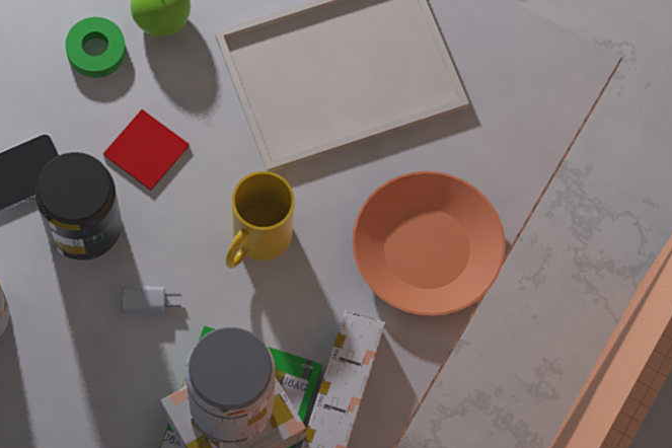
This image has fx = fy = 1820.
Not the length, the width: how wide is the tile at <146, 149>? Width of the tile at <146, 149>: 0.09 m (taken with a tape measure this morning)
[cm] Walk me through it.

Actual size = 9.0 cm (your figure)
There's nothing to calculate: the width is 9.0 cm.
